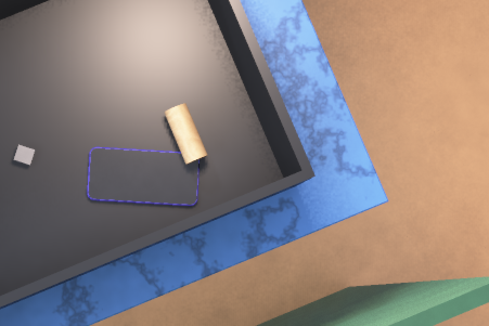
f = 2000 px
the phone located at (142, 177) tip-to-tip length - 16 cm
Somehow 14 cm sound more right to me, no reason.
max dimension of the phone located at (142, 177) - 16 cm
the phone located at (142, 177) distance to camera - 288 cm
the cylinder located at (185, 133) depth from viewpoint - 285 cm
